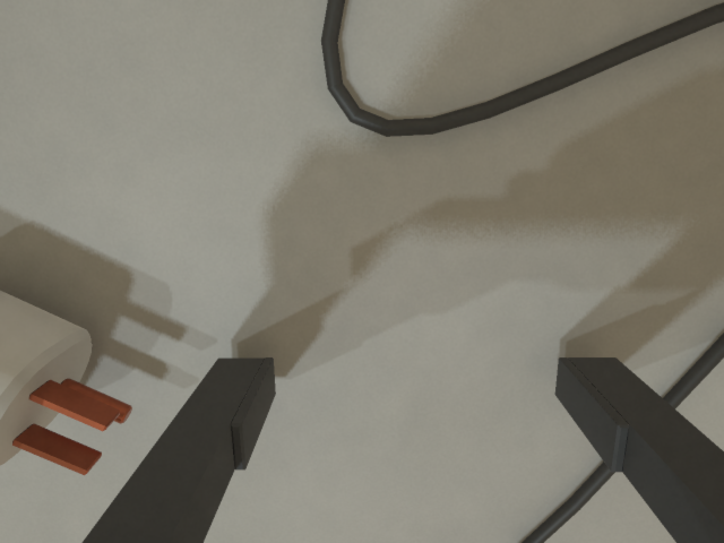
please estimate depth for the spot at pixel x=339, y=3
Roughly 10 centimetres from the viewpoint.
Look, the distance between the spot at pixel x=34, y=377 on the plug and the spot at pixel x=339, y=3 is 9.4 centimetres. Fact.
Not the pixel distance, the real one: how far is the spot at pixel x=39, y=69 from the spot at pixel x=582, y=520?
It comes to 17.2 centimetres.
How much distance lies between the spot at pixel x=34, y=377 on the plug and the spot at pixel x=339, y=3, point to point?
Straight line: 9.4 centimetres.
